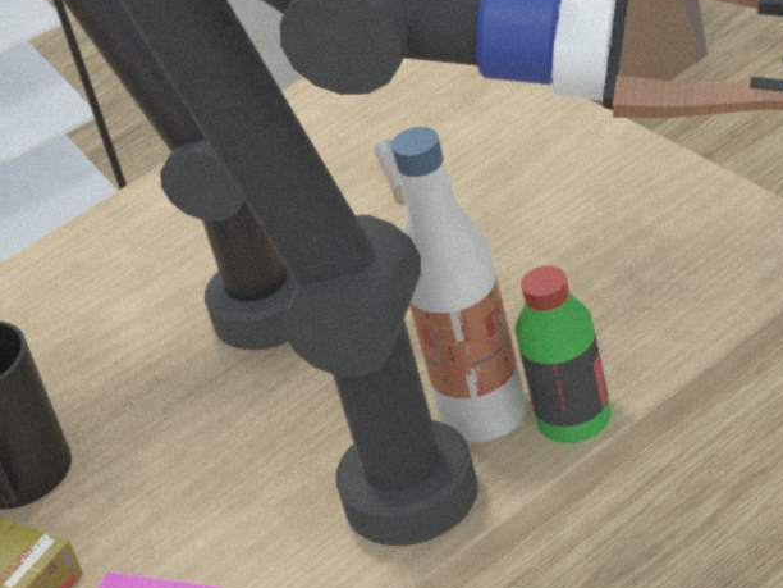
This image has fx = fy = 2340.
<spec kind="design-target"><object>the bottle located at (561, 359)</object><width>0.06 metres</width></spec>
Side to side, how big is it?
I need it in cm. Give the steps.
Depth ≈ 152.1 cm
Opposite edges: (522, 363), (597, 345)
Size in the image = √((597 - 522)² + (363 - 345)²) = 77 px
True size = depth × size in the image / focal length = 152.1 × 77 / 2340 = 5.0 cm
